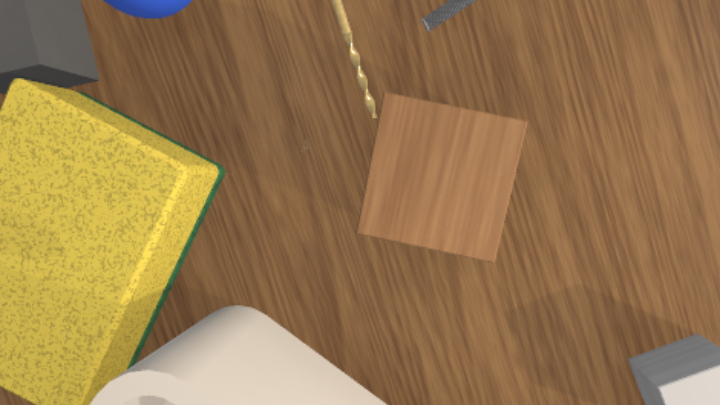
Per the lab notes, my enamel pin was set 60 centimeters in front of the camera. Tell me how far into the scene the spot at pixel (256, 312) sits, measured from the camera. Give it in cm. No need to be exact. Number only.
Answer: 23
